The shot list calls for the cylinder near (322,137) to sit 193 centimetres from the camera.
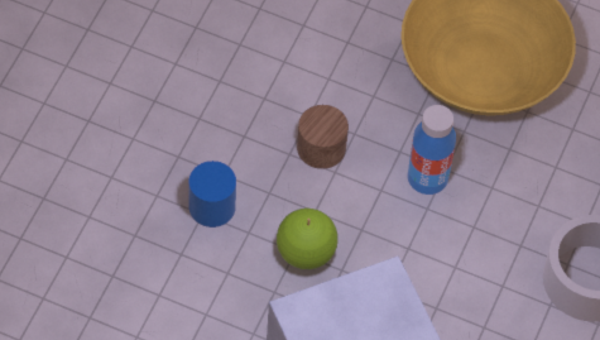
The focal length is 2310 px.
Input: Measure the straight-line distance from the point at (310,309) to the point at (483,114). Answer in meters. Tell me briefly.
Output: Around 0.31 m.
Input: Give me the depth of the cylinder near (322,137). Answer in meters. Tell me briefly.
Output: 2.32 m.
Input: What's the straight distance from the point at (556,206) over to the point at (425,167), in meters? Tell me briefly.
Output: About 0.15 m.
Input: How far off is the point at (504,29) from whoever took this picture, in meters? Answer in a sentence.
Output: The camera is 2.44 m from the point at (504,29).
